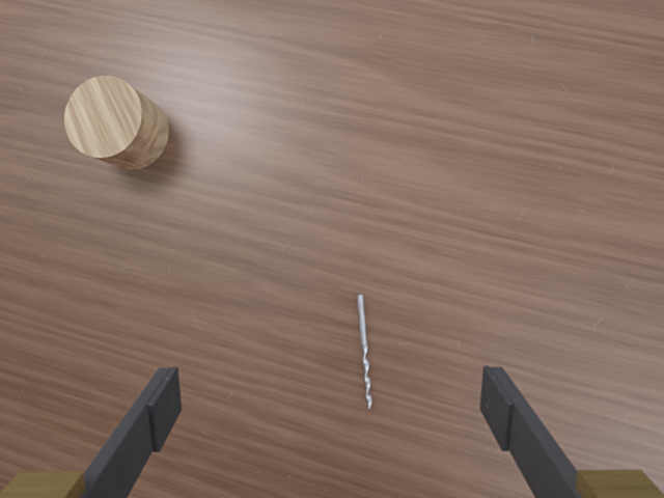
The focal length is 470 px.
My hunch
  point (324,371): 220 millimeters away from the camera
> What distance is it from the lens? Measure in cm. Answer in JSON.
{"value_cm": 26.6}
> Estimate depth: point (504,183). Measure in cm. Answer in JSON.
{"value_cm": 25.8}
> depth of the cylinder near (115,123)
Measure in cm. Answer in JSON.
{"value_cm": 25.7}
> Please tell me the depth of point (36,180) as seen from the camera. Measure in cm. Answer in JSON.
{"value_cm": 29.6}
